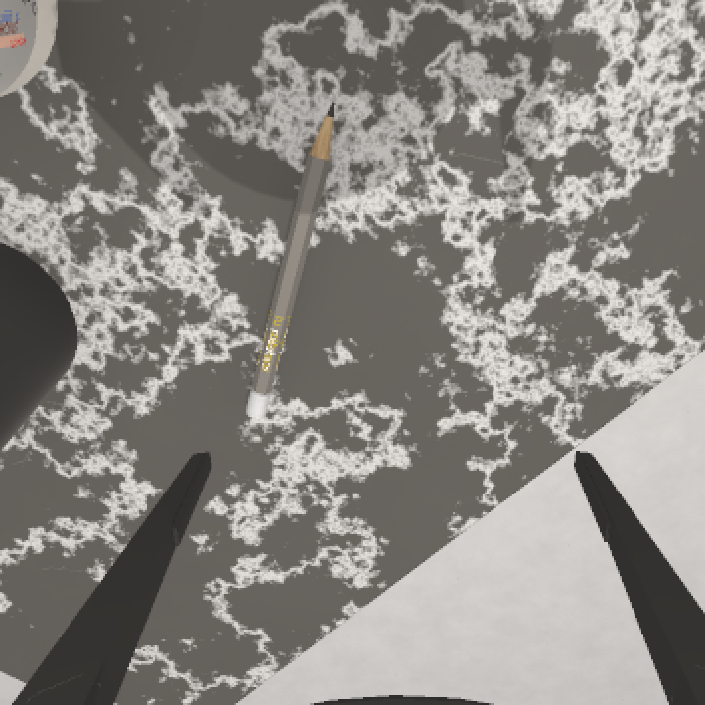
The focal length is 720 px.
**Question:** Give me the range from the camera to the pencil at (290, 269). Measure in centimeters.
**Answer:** about 27.3 cm

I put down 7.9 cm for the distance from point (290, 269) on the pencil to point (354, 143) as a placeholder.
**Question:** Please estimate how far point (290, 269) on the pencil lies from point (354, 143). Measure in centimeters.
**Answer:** about 5.1 cm

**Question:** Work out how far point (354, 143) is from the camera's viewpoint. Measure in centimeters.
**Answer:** about 25.8 cm

